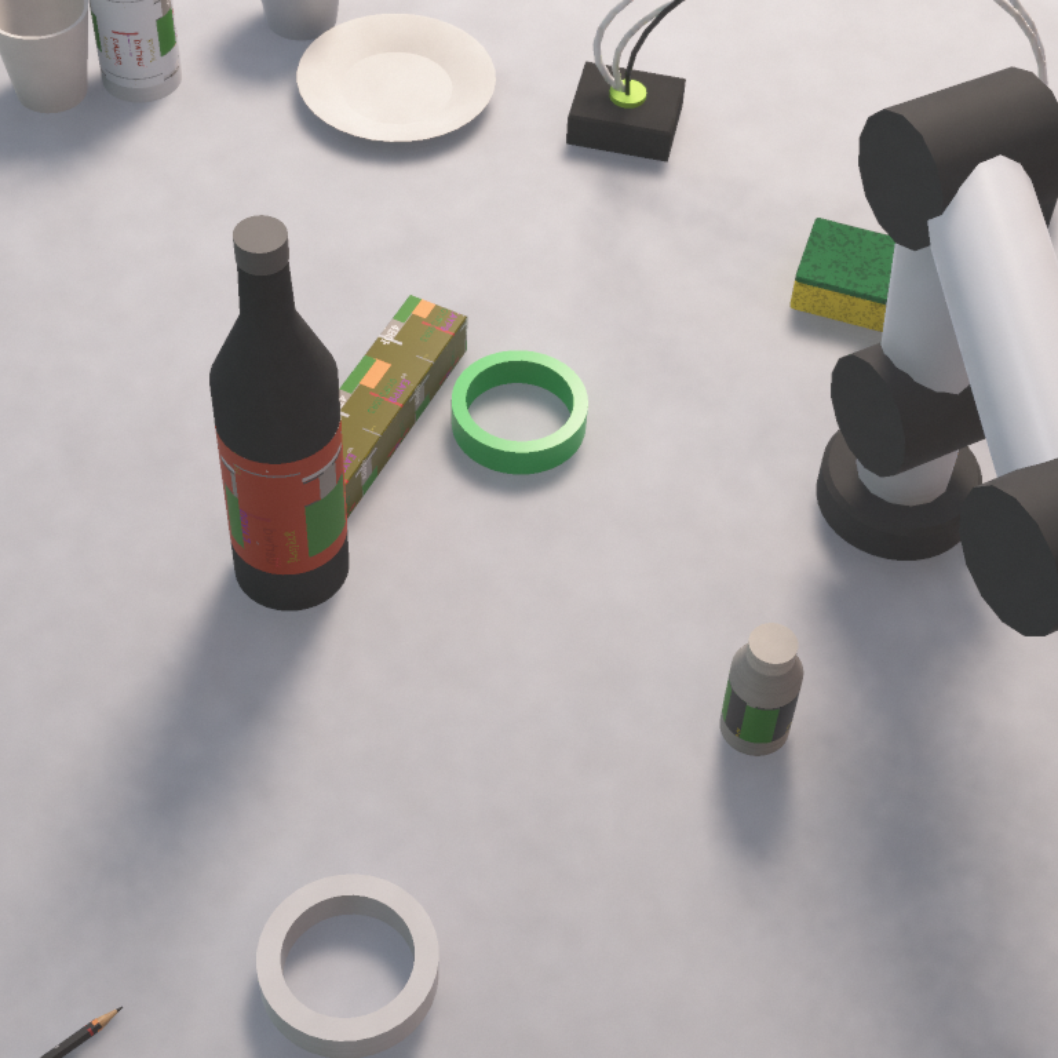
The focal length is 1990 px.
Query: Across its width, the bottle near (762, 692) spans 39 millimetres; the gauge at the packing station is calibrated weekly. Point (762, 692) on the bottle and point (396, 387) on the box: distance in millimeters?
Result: 315 millimetres
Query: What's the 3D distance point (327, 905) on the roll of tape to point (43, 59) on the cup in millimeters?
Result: 659 millimetres
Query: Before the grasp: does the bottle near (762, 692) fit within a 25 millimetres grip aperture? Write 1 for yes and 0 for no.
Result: 0
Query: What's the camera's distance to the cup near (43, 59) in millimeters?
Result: 1358 millimetres
